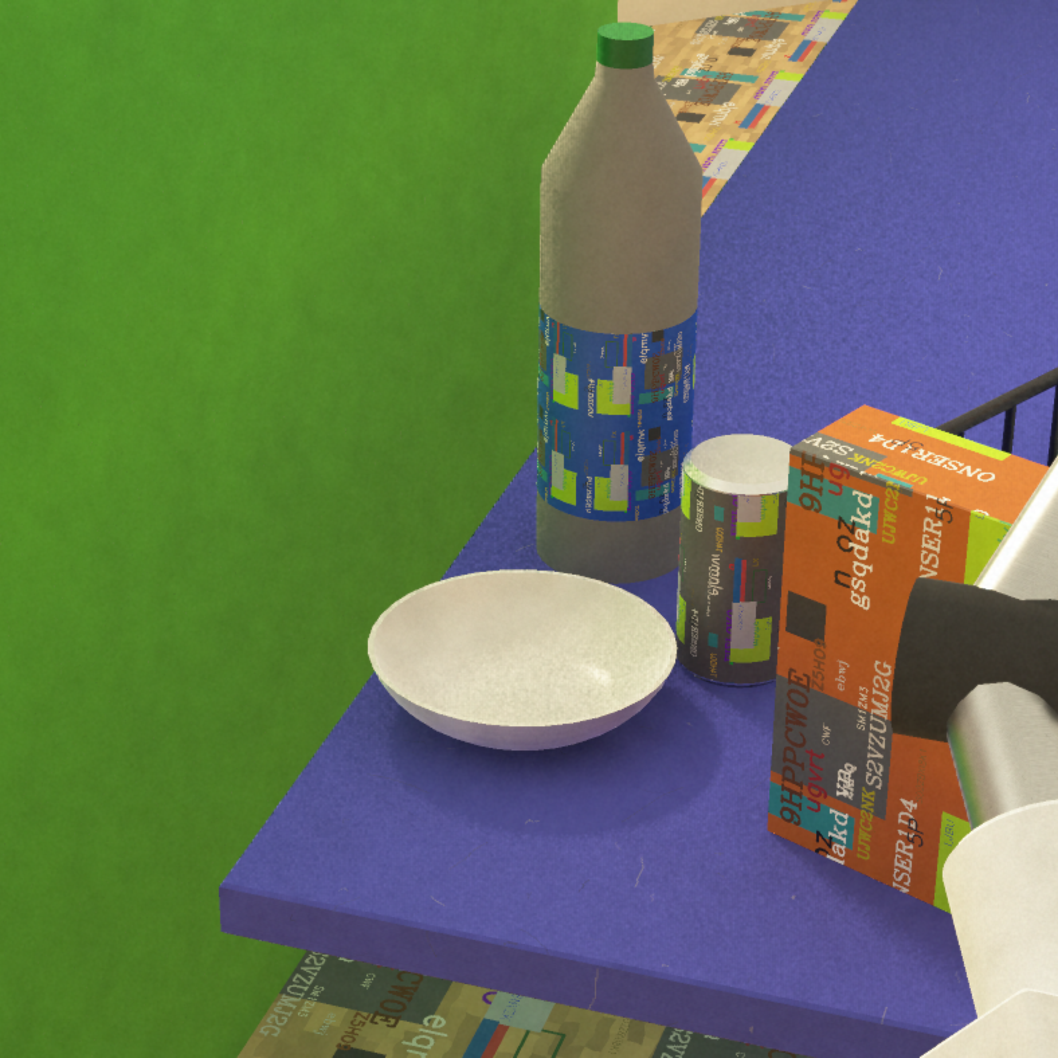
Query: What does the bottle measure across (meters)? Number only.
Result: 0.09
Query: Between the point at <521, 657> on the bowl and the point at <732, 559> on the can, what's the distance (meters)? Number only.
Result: 0.13
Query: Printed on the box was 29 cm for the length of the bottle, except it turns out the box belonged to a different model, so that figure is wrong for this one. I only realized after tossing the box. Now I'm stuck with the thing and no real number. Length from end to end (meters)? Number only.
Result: 0.32
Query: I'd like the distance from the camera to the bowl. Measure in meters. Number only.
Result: 1.53
